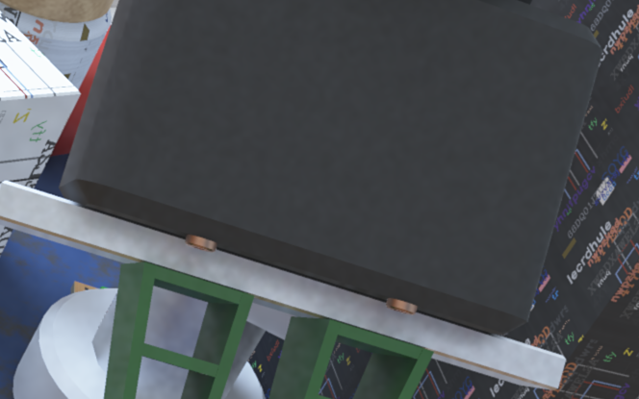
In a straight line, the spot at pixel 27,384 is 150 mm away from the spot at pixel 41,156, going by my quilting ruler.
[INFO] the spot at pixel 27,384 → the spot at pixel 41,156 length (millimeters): 150
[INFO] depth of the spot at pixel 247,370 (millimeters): 940
